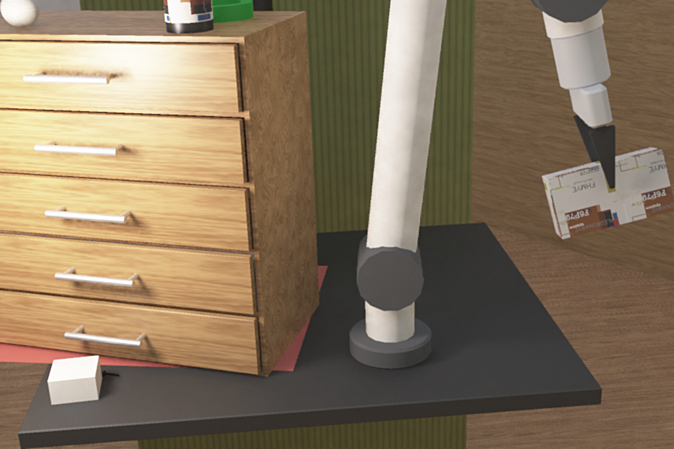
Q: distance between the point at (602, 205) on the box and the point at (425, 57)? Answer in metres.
0.35 meters
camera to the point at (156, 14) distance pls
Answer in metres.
1.48 meters
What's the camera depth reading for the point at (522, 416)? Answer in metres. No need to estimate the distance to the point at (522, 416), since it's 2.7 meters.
2.7 meters
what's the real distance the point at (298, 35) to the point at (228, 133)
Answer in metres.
0.24 meters
